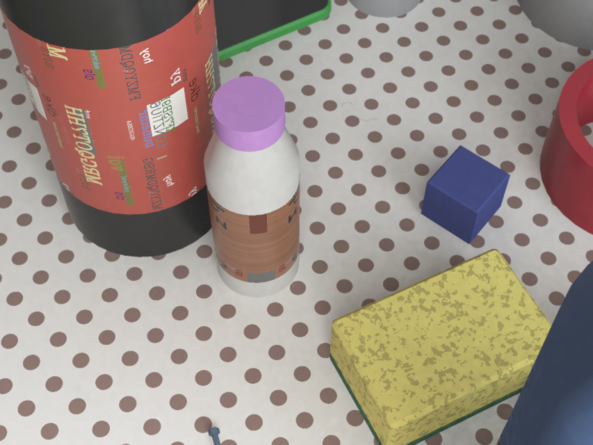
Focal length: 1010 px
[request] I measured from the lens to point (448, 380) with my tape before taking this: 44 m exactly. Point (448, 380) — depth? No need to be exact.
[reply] About 44 cm, going by the photo. Is 44 m a typo?
